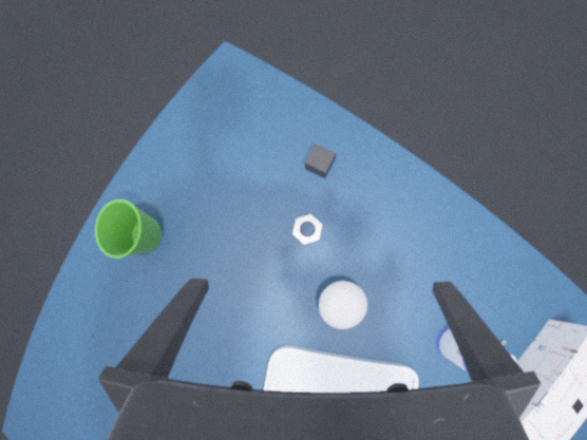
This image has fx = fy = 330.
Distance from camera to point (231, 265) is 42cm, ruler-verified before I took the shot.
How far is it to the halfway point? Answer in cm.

21 cm

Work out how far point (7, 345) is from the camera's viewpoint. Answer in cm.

approx. 112.8 cm

